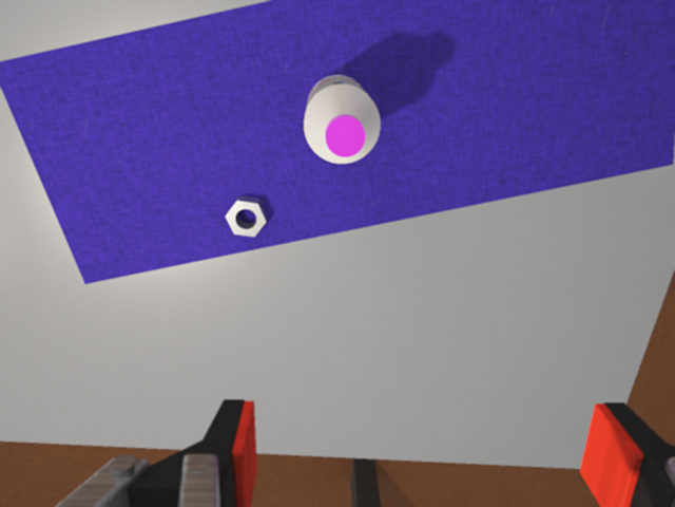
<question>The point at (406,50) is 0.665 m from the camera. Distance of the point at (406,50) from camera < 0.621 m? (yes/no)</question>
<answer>No</answer>
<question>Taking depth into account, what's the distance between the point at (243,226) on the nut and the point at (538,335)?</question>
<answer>Roughly 0.484 m</answer>
